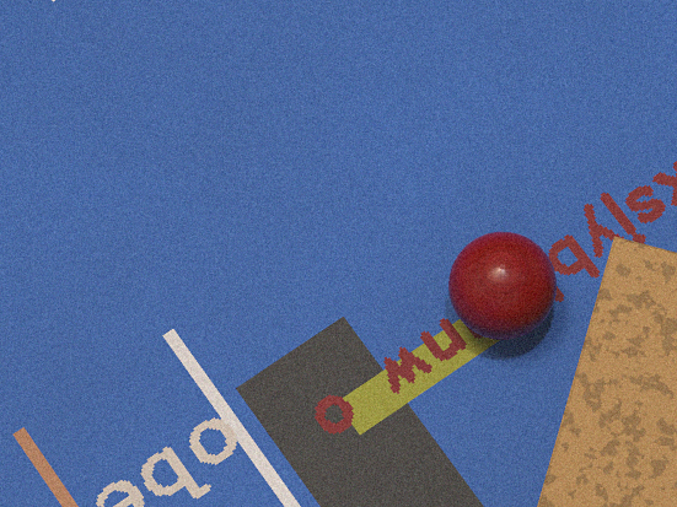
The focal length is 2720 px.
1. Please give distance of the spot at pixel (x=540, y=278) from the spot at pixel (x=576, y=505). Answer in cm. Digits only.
7
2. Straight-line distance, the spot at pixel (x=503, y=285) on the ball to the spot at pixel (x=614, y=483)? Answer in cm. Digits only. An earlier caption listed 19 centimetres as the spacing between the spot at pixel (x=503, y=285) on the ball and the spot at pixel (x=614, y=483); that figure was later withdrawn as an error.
6
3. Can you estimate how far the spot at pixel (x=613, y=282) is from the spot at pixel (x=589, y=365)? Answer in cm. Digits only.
2
